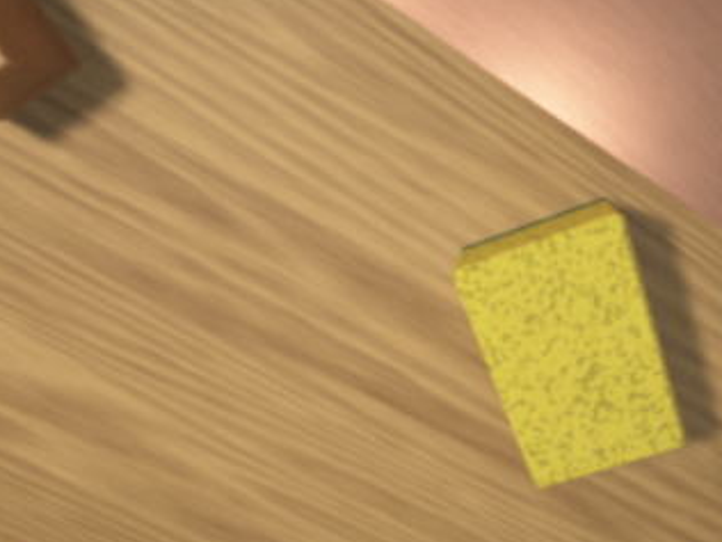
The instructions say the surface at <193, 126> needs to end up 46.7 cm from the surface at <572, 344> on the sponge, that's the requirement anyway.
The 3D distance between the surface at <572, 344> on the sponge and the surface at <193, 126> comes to 17.8 cm.
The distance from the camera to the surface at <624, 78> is 25.9 cm.
